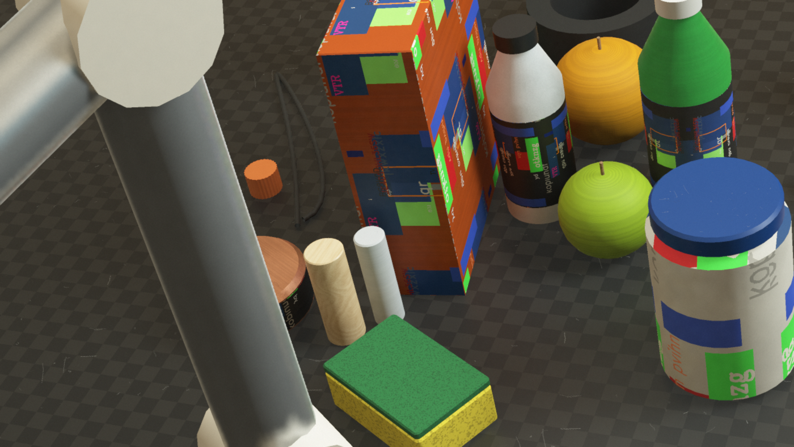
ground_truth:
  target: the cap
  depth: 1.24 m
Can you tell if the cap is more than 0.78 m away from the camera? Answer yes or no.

Yes

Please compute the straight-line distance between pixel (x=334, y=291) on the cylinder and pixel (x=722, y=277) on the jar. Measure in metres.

0.28

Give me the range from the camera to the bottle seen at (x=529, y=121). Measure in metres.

1.1

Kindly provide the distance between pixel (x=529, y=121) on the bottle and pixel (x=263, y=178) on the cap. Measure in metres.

0.24

